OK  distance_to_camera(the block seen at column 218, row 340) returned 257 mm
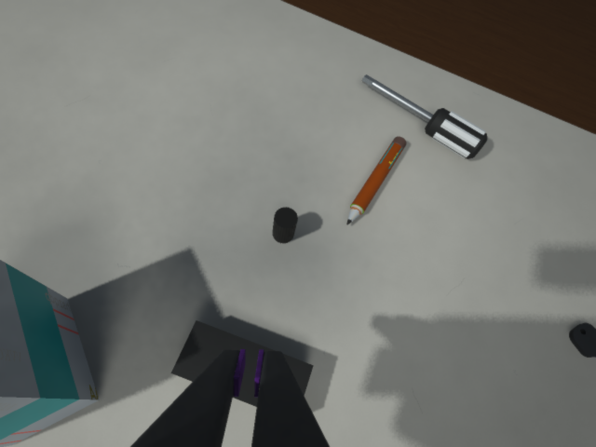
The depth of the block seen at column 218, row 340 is 257 mm.
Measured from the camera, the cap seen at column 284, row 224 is 297 mm away.
